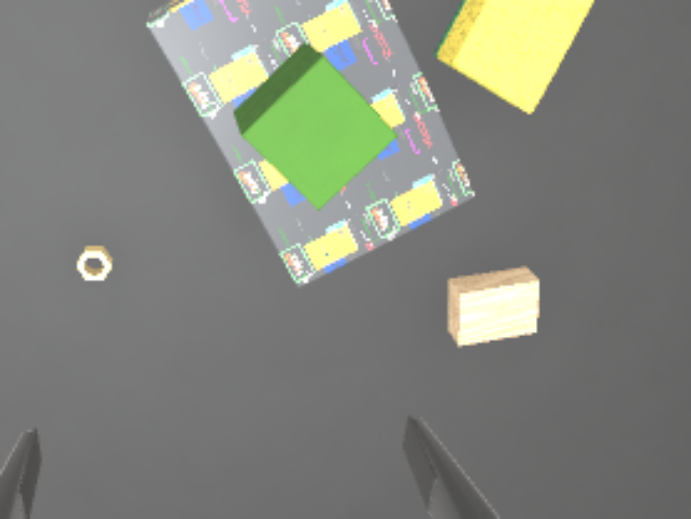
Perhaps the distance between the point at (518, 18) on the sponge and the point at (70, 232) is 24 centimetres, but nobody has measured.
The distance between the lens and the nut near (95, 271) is 46 centimetres.
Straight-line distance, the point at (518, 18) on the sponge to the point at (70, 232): 30 centimetres.
